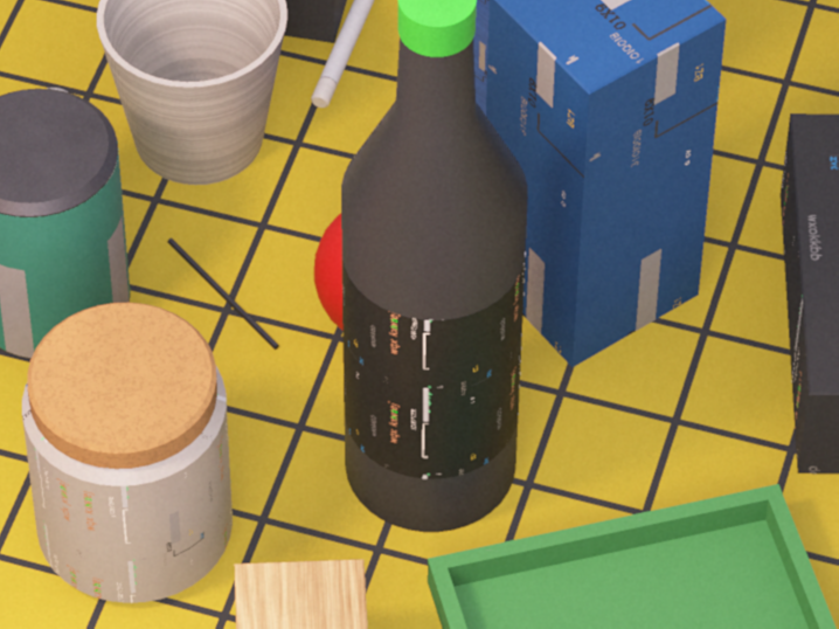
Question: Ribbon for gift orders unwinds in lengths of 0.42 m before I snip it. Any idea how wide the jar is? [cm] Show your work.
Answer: Distance from the camera ≈ 160.0 cm
Edge pixels: (28, 458), (228, 447)
Span in pixels = sqrt((228 - 28)^2 + (458 - 447)^2) = 200 px
Focal length ≈ 3820 px
Real span = distance from the camera * span in pixels / focal length = 160.0 * 200 / 3820 = 8.4 cm
